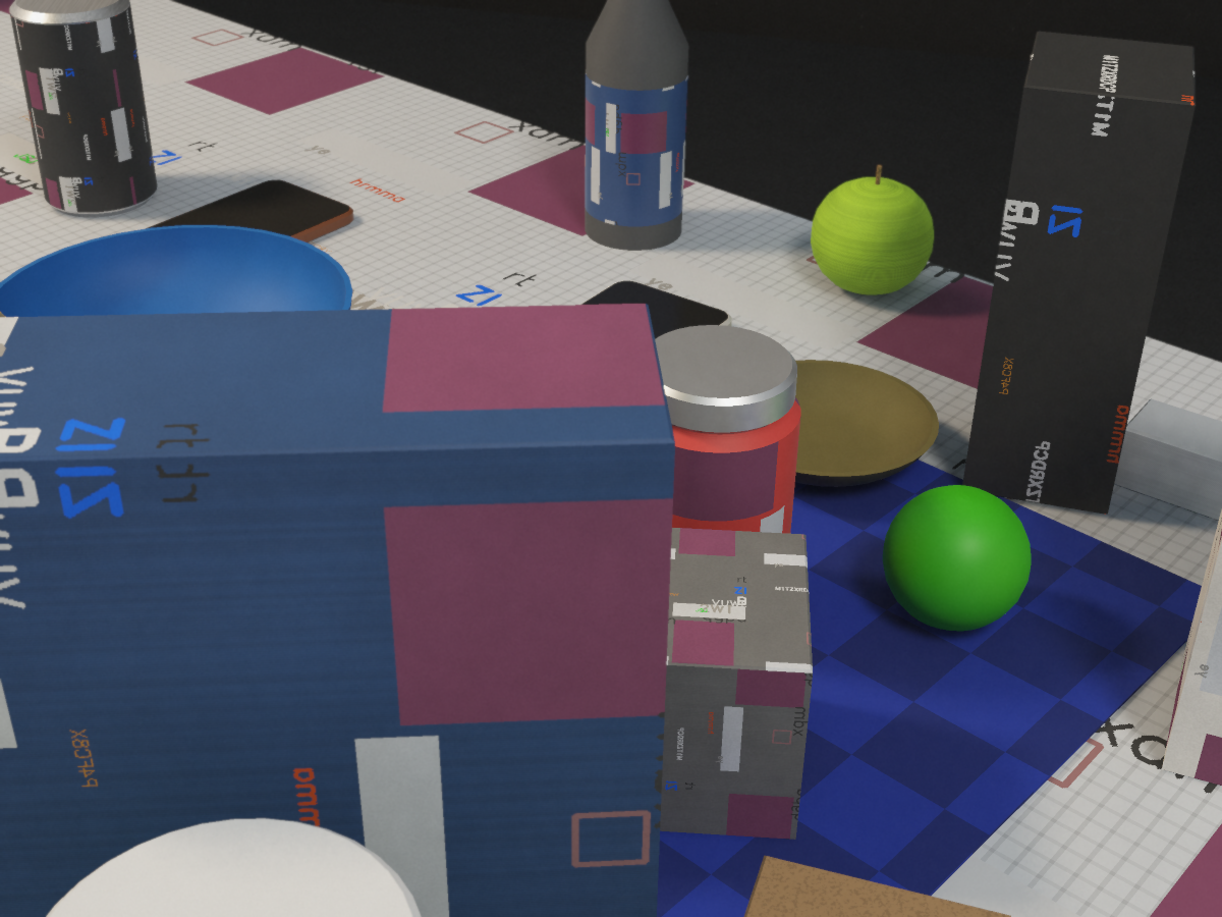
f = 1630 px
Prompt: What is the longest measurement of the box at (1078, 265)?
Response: 19.8 cm

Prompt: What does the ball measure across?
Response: 5.5 cm

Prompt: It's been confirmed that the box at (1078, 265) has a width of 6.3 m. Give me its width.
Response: I think there's been a mix-up: it looks like 6.3 cm, not 6.3 m.

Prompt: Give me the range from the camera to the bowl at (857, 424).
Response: 76.6 cm

